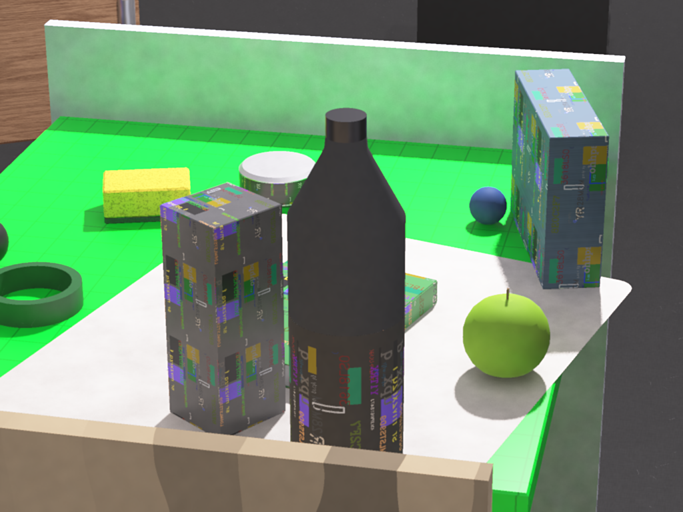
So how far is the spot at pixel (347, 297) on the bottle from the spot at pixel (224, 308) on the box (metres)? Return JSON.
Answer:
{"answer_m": 0.17}
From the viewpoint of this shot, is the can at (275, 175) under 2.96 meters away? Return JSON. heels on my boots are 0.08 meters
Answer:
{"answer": true}
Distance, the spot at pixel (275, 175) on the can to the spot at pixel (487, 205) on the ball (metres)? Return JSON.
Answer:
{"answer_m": 0.23}
